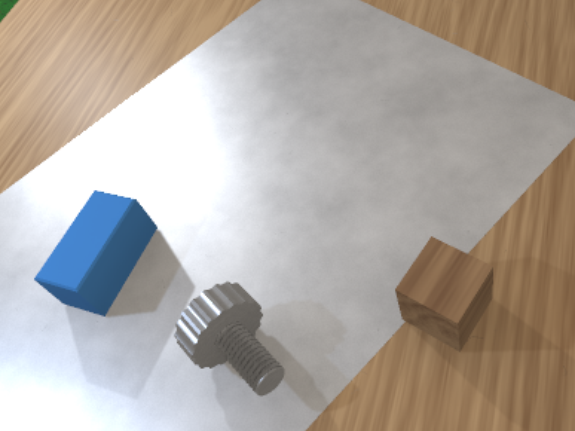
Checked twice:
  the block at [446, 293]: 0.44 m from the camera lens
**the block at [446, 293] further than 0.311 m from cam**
yes

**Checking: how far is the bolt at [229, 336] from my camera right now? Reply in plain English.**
Depth: 0.474 m.

